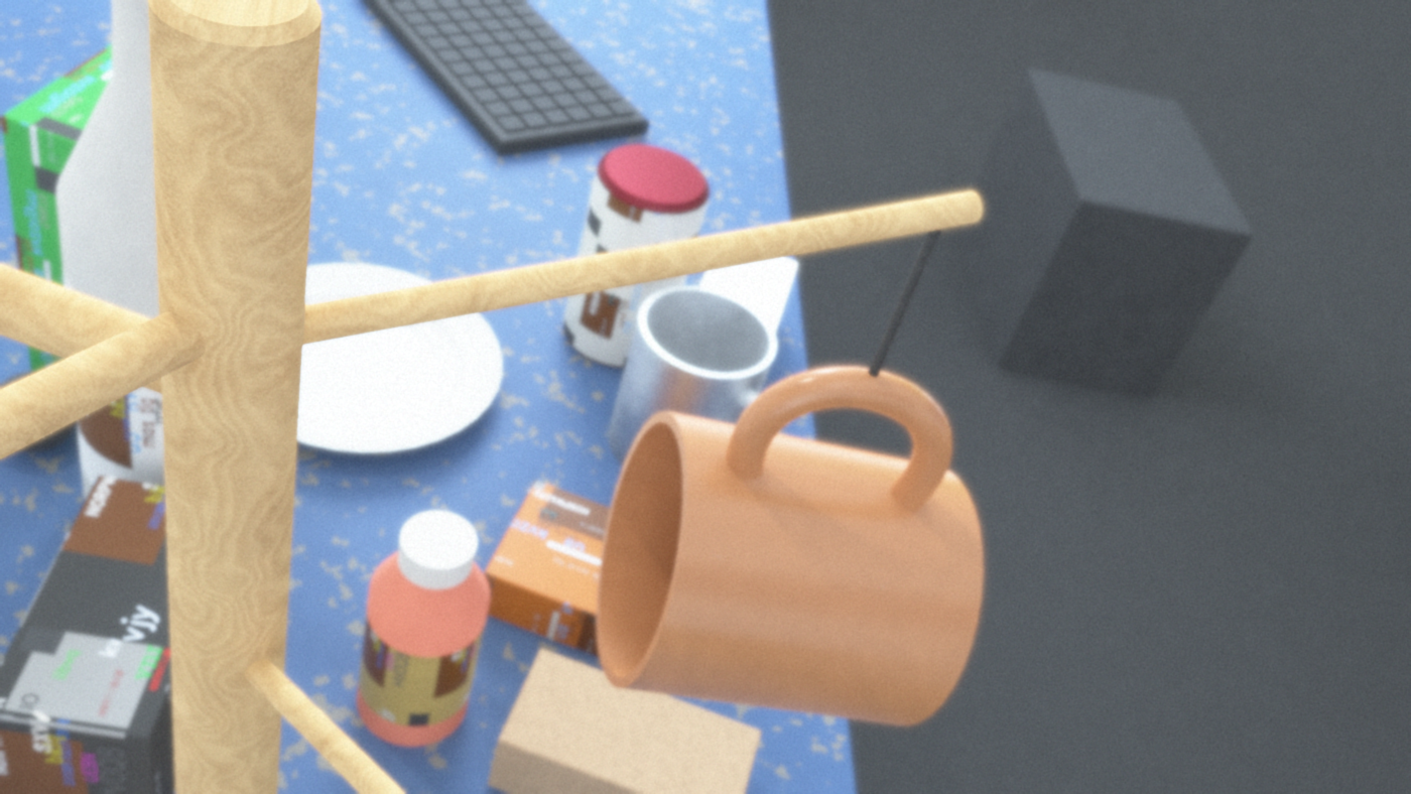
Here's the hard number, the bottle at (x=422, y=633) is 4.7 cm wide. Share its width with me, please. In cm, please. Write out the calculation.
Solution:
True size = 4.7 cm (given)
Answer: 4.7 cm
